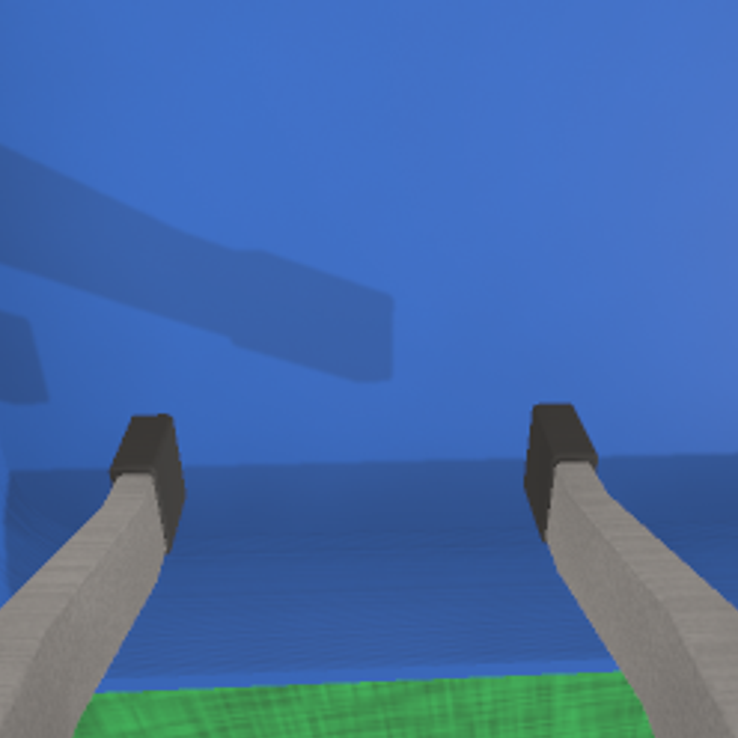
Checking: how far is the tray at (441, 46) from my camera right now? 4.9 inches
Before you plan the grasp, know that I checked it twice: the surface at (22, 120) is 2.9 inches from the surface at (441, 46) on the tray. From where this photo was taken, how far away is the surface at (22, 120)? 5 inches
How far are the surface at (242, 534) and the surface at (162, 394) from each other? 1.7 inches
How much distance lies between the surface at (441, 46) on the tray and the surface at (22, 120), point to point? 2.9 inches
